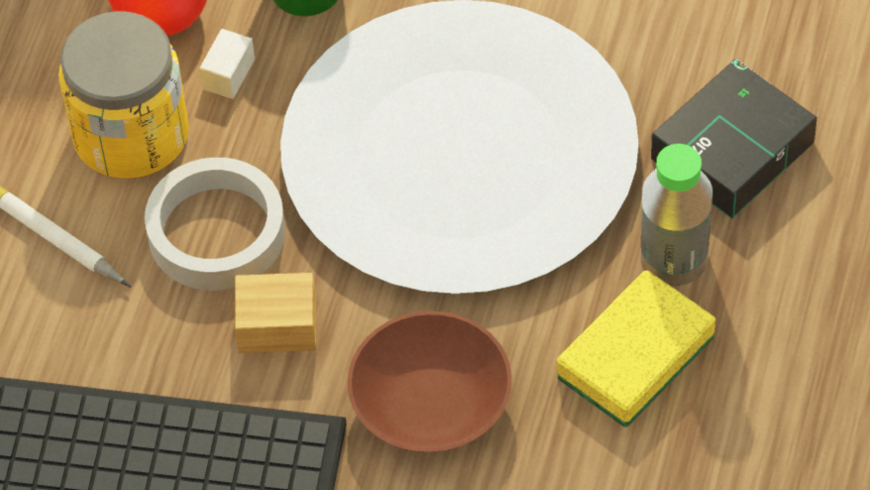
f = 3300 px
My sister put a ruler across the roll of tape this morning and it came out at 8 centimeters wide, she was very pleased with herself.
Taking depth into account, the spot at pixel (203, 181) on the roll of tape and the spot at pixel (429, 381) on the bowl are 19 centimeters apart.
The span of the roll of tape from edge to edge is 8 centimeters.
